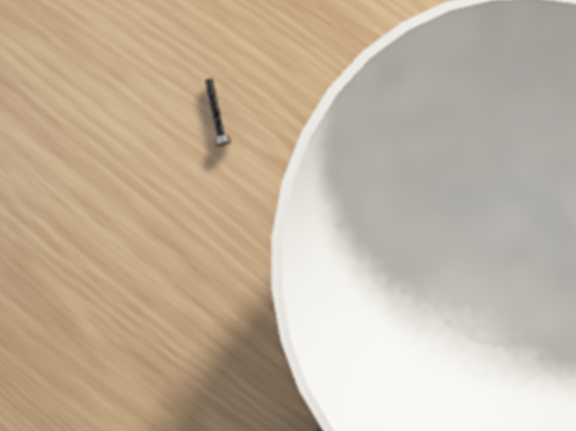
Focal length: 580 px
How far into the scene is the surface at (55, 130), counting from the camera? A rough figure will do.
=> approximately 26 cm
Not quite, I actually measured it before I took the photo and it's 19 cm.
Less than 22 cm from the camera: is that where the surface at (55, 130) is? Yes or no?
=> yes
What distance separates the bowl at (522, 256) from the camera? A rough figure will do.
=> approximately 17 cm
